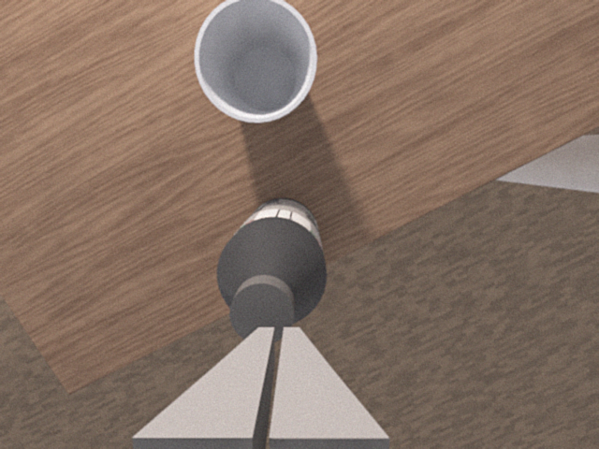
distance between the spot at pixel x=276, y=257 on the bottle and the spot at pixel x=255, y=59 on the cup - 214 mm
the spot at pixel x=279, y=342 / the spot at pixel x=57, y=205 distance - 915 mm
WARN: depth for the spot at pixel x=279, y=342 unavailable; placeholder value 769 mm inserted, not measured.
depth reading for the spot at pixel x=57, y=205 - 378 mm
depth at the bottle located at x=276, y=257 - 214 mm
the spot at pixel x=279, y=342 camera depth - 1196 mm
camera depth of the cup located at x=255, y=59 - 350 mm
